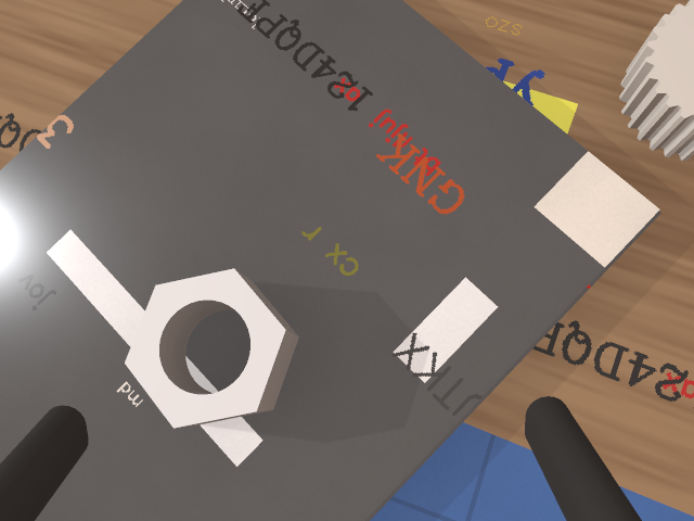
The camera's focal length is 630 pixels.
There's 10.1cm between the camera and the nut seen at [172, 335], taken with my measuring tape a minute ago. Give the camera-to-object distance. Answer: 10.1cm.
